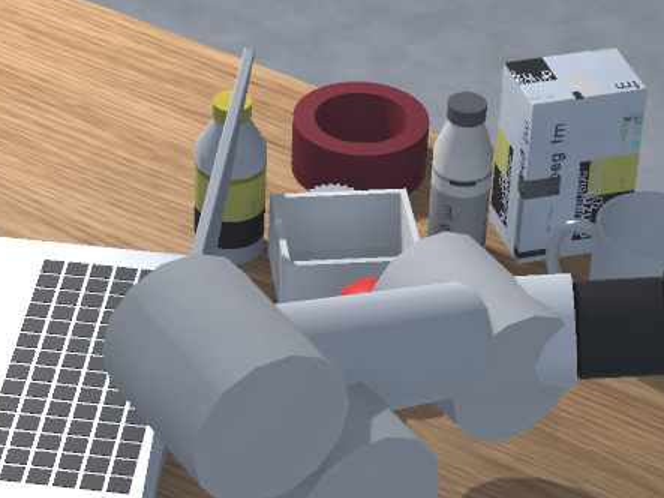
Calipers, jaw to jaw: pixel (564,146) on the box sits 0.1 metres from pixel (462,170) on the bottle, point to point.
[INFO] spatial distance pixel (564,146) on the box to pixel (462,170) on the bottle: 0.1 metres
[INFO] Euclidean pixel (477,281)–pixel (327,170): 0.47 metres
